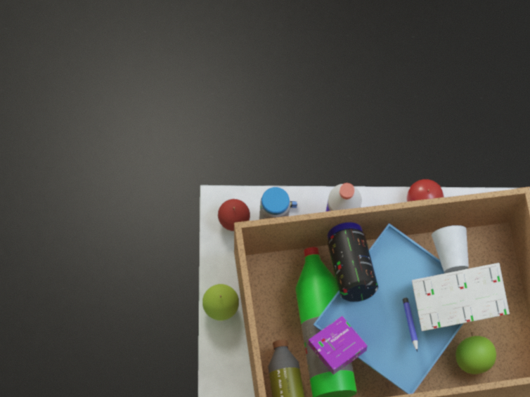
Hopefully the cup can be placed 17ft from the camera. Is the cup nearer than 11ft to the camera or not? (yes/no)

yes

